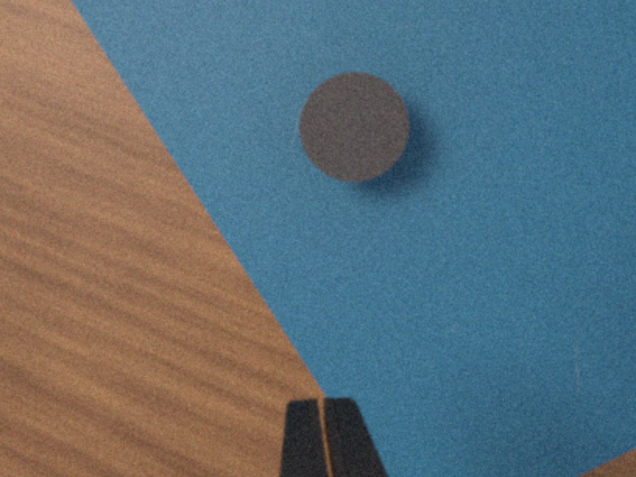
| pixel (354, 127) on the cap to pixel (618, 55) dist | 68 mm. |
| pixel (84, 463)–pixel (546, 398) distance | 134 mm. |
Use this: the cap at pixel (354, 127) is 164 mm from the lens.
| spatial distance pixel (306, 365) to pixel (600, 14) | 113 mm. |
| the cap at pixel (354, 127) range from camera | 164 mm. |
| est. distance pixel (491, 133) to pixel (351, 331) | 62 mm. |
